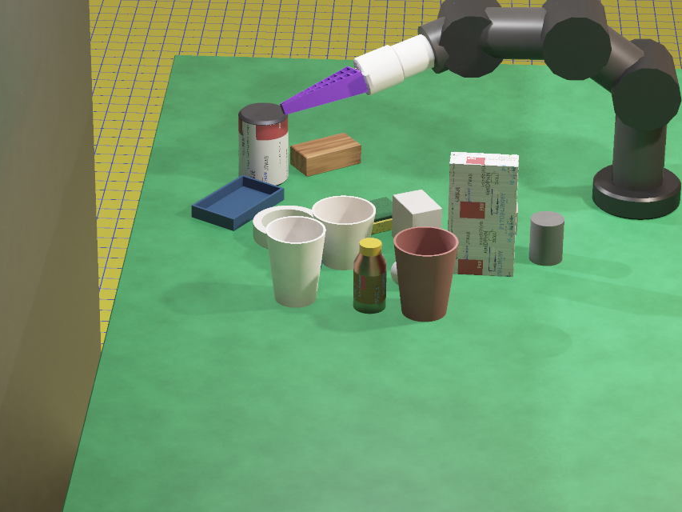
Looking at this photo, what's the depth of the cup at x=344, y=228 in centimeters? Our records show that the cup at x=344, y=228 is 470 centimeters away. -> You said it's 470 centimeters.
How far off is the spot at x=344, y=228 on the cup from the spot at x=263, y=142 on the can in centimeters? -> It comes to 36 centimeters.
